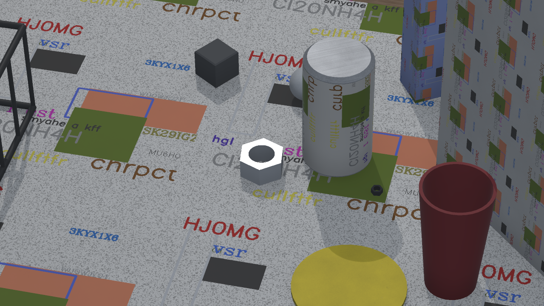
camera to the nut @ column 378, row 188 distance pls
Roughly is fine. Somewhere near 173 cm.
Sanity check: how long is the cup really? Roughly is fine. Roughly 12 cm at its longest.
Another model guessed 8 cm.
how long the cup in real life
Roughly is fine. About 12 cm, I think.
